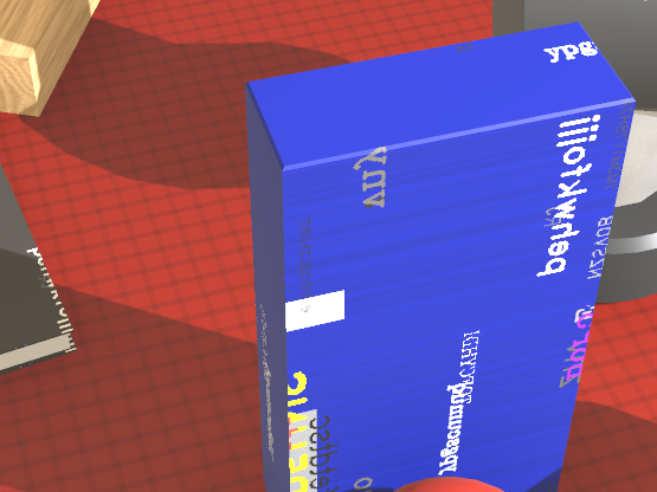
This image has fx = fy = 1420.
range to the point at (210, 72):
66 cm.
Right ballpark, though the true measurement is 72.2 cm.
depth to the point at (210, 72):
72.2 cm.
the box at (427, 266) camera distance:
42.3 cm.
